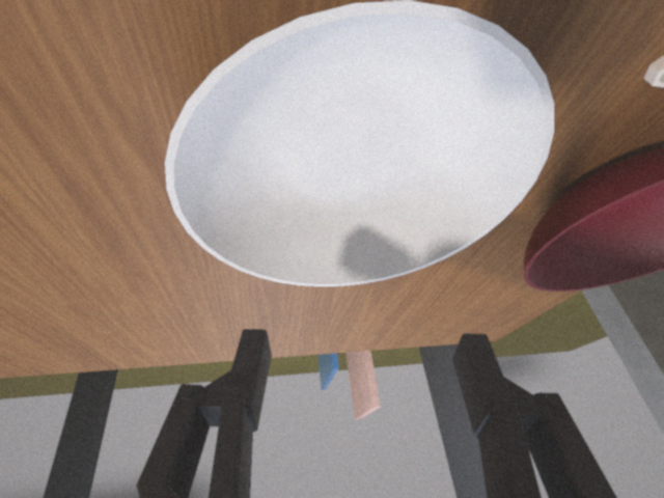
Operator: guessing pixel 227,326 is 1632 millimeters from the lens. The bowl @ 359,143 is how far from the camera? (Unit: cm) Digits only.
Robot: 17.5
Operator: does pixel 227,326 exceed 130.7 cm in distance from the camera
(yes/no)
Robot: No.
